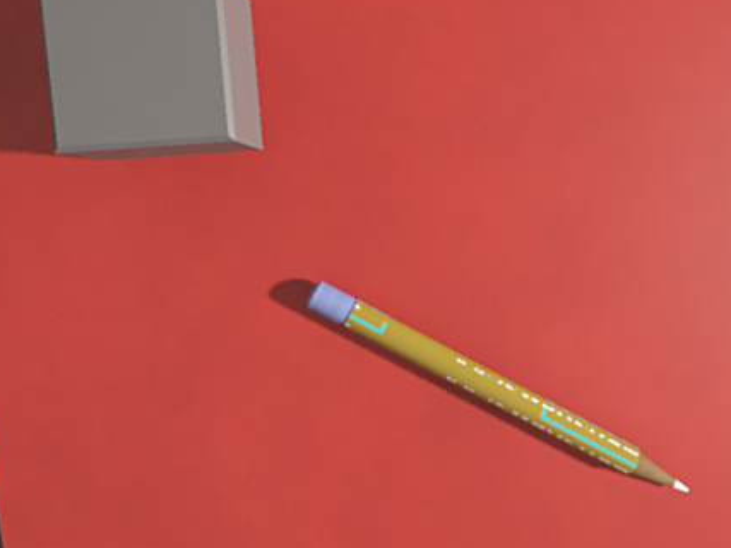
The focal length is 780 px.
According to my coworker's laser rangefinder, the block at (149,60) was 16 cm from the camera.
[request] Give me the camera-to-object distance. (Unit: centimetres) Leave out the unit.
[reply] 16
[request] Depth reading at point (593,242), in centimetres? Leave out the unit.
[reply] 19.8
